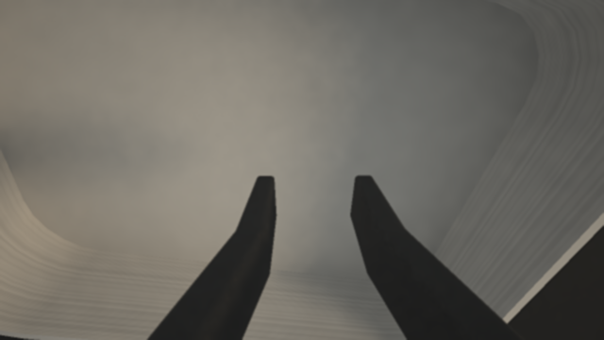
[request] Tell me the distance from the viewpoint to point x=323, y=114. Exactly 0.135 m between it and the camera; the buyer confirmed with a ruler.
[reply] 0.135 m.
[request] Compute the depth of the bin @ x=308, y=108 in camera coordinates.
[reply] 0.133 m.
